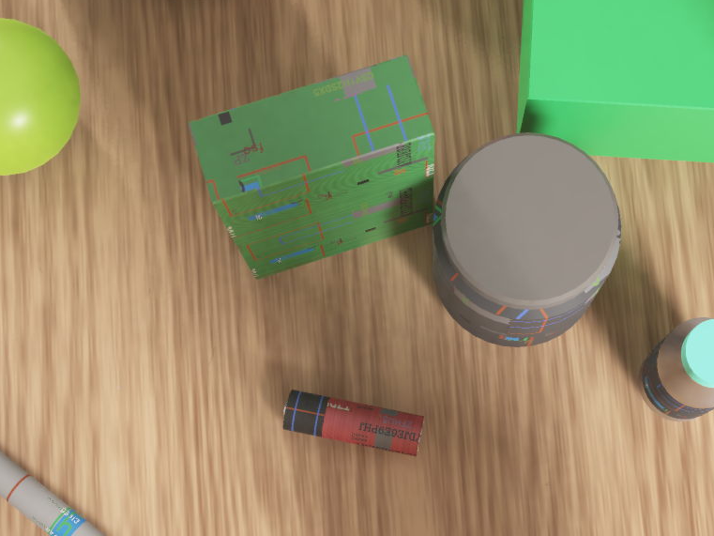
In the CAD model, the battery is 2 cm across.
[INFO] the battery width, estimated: 2 cm
